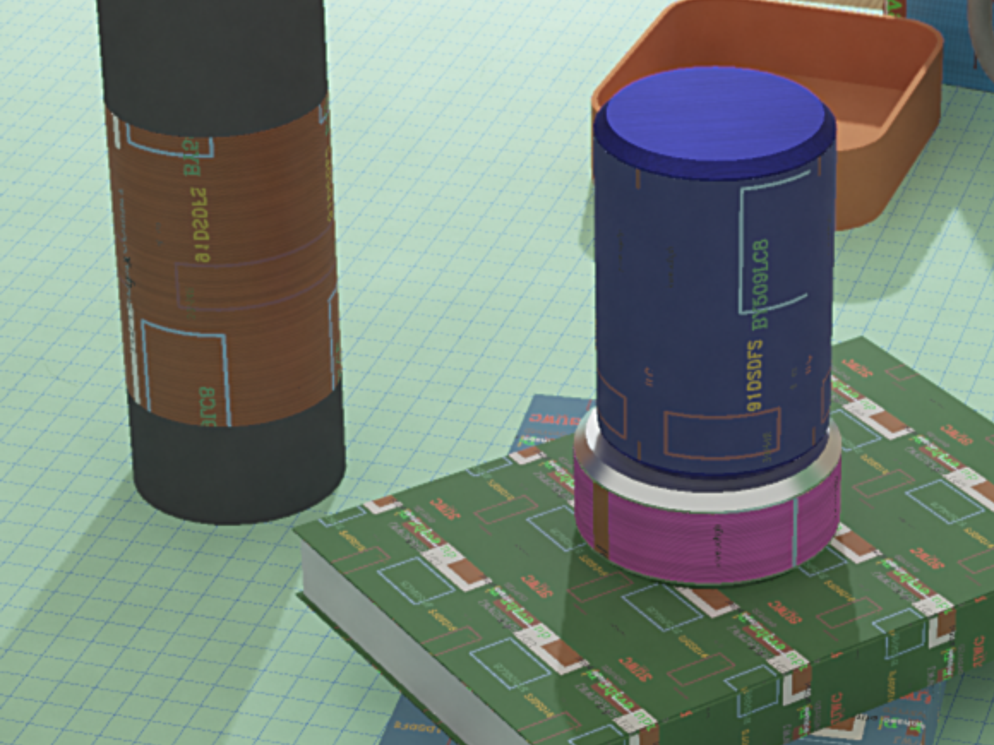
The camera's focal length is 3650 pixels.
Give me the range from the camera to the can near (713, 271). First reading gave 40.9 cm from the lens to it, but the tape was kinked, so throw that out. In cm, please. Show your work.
Physical span ≈ 12.7 cm
Opposite edges: (715, 67), (715, 480)
Span in pixels = 480 - 67 = 413 px
Distance = focal length · physical span / span in pixels = 3650 · 12.7 / 413 = 112.2 cm
